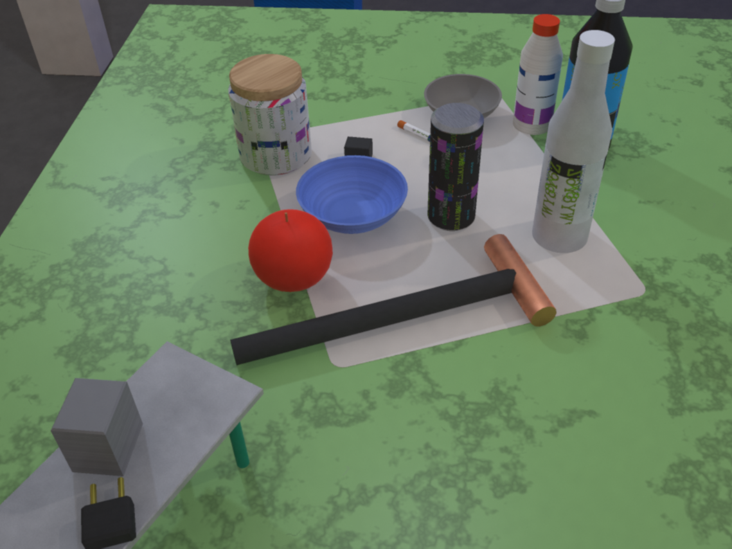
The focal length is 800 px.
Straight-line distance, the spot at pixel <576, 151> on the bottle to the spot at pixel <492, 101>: 29.8cm.
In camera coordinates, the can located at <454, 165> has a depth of 80.7cm.
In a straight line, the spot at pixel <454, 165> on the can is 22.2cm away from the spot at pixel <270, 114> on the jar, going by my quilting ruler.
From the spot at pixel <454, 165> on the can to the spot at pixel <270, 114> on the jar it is 22.2cm.
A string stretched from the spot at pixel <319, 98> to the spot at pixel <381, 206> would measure 25cm.
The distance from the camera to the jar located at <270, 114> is 88.7cm.
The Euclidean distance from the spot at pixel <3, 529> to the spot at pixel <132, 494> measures 8.7cm.
